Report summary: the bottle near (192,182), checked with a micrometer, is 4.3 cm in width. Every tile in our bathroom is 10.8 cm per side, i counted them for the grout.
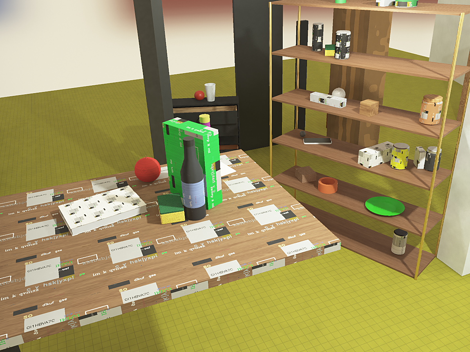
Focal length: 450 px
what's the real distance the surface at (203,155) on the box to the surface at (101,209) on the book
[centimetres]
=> 24.6 cm
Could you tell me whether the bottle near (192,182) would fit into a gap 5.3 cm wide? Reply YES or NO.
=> YES
